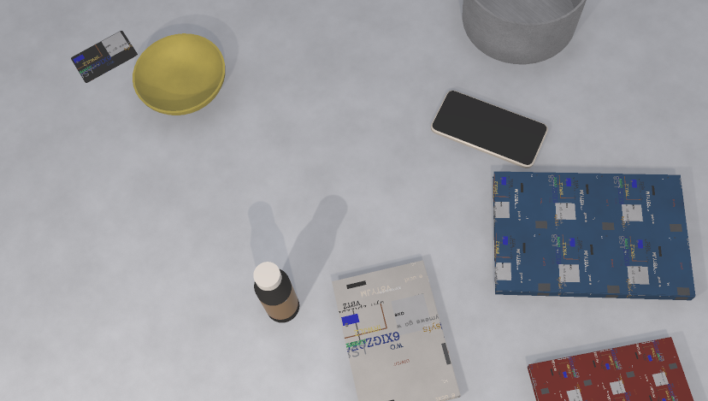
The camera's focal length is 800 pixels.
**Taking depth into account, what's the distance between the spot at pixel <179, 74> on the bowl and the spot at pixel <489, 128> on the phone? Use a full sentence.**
The spot at pixel <179, 74> on the bowl and the spot at pixel <489, 128> on the phone are 44.9 centimetres apart.

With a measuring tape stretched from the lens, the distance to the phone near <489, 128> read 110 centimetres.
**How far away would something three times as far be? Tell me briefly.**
That comes to 330 centimetres.

